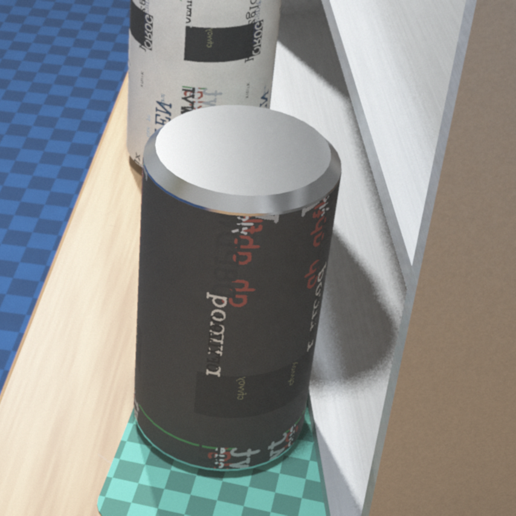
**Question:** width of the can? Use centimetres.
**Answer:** 6.4

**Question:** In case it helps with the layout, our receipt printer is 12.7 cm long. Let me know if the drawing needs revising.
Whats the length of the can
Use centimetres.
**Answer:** 13.2

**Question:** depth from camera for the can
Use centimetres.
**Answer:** 39.1

